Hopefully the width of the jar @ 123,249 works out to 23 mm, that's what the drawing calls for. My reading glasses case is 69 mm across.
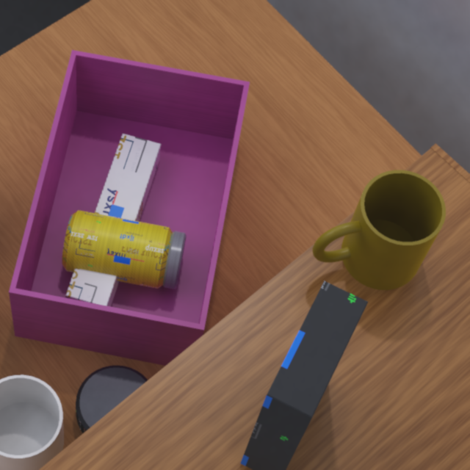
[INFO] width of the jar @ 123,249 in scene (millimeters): 67
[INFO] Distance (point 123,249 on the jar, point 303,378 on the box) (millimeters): 495
